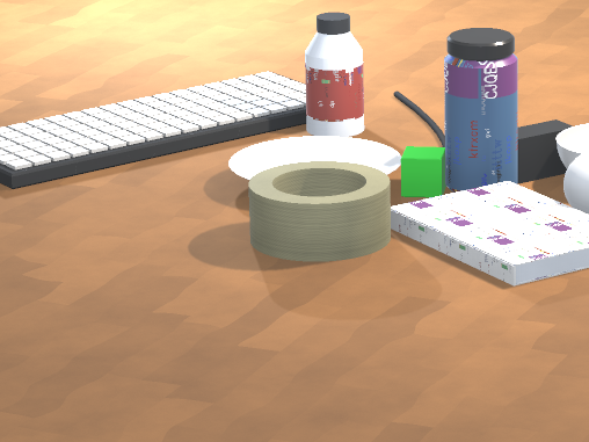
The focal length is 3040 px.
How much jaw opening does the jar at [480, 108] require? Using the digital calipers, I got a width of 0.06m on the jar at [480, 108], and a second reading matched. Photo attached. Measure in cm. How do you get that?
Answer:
Physical span = 6.0 cm (given)
No estimate is needed, so the answer is 6.0 cm.
